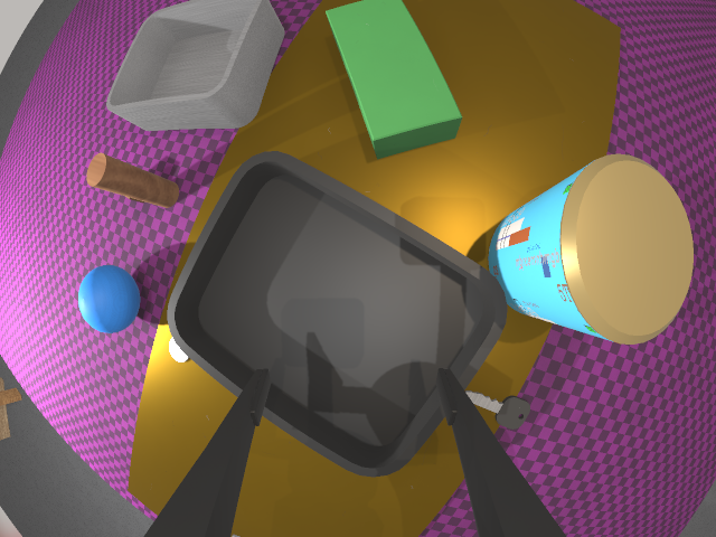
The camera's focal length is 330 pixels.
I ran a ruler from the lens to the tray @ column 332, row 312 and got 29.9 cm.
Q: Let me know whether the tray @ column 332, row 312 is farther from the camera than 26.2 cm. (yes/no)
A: Yes
